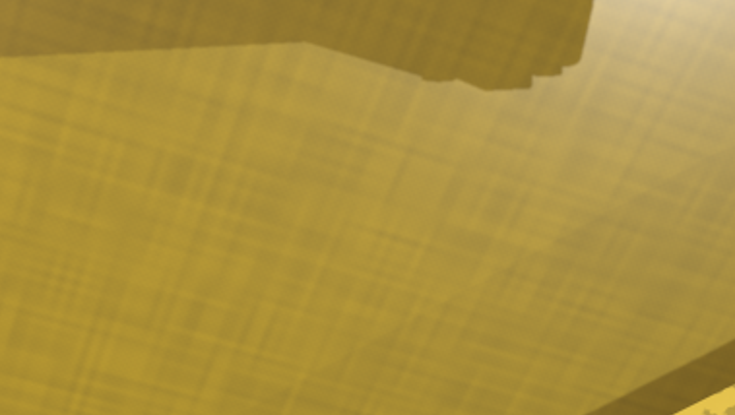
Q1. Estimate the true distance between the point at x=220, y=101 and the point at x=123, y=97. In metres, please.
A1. 0.015 m

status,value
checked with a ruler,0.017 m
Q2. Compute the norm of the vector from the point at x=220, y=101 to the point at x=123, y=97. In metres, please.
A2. 0.017 m

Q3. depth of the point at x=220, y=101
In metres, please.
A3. 0.214 m

